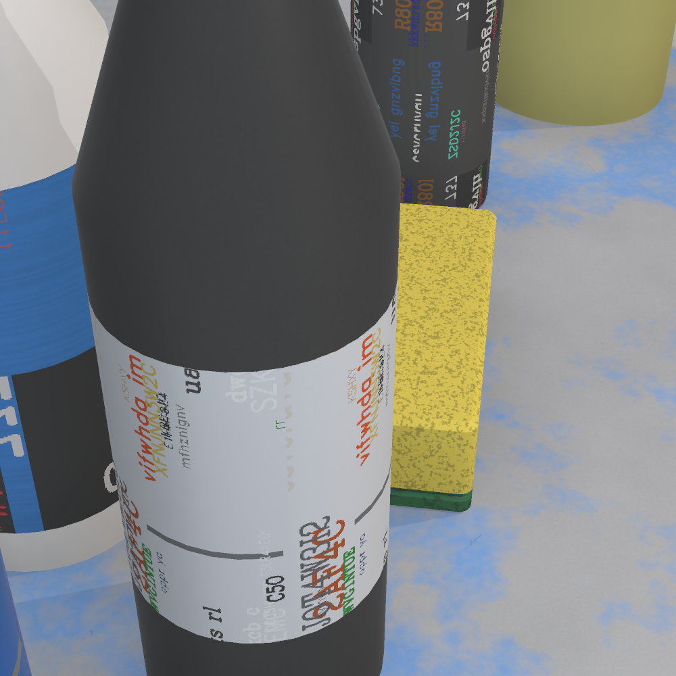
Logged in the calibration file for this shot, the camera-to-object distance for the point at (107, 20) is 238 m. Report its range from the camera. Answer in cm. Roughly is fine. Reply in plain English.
Roughly 238cm. The 238 m figure must have the wrong number or unit.

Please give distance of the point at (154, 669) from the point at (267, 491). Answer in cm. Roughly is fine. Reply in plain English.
The distance is about 8cm.

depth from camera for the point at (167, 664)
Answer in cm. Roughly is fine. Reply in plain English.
It's 28cm away.

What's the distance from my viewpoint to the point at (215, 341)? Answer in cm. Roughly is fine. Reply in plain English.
Depth: 21cm.

